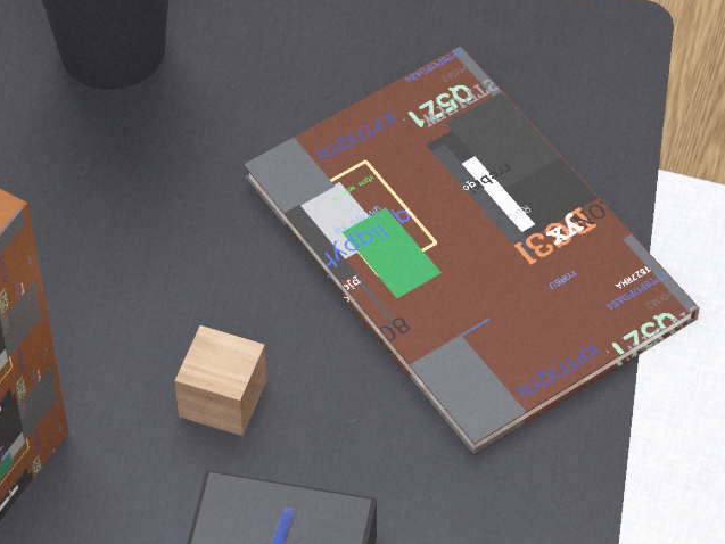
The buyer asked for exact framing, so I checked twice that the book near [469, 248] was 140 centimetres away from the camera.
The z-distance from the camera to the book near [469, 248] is 140 centimetres.
